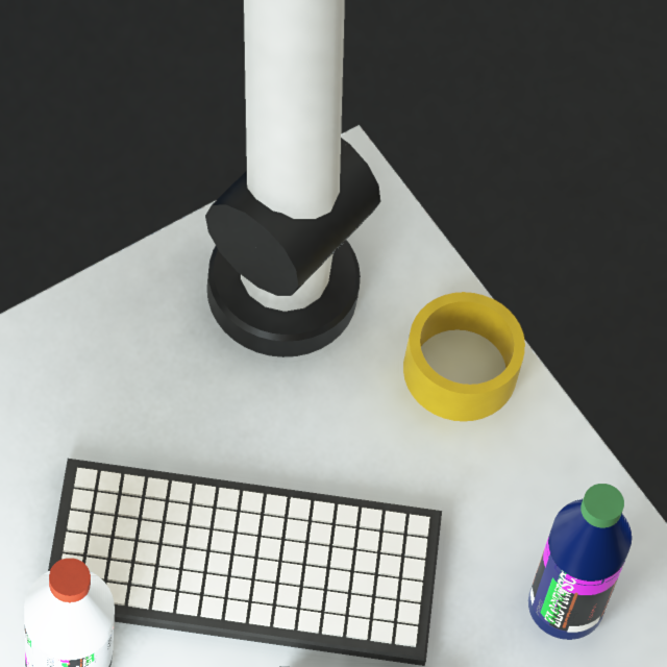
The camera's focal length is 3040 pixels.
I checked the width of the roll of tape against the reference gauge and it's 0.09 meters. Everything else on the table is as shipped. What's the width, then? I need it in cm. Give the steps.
Actual span = 9.0 cm (as stated)
No estimate is needed, so the answer is 9.0 cm.
